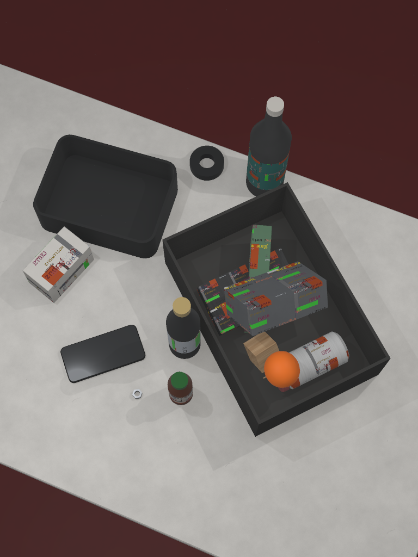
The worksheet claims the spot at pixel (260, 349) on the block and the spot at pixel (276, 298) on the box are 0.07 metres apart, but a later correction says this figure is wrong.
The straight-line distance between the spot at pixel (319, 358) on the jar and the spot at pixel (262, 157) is 0.38 metres.
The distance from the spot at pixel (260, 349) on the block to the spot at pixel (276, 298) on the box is 0.11 metres.
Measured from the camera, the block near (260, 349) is 1.63 metres away.
